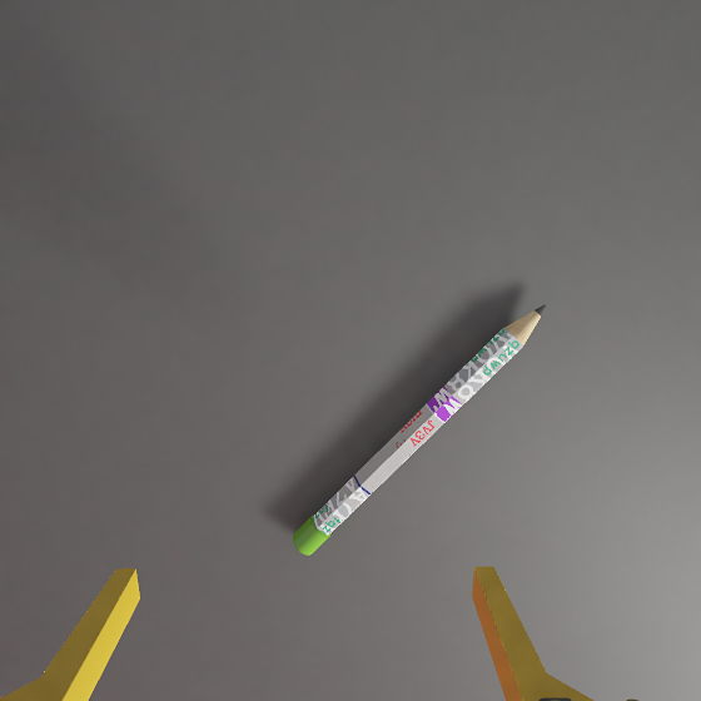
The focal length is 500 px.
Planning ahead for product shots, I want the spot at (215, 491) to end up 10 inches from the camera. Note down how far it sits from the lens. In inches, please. Estimated at 8 inches.
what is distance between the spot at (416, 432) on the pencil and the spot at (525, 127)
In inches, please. It's about 4 inches.
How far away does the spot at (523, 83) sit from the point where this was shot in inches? Estimated at 6 inches.
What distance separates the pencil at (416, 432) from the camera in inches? The pencil at (416, 432) sits about 7 inches away.
